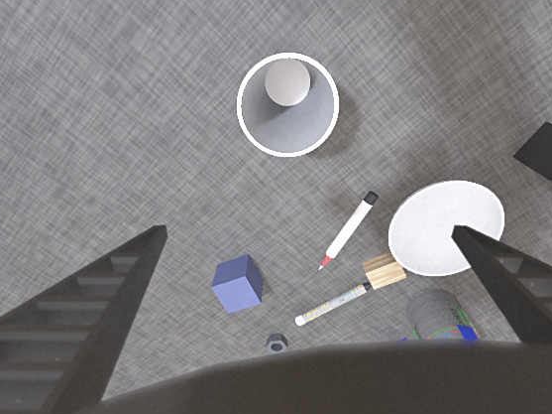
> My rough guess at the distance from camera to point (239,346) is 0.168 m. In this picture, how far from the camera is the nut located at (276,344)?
approximately 0.514 m
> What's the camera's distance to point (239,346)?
approximately 0.521 m
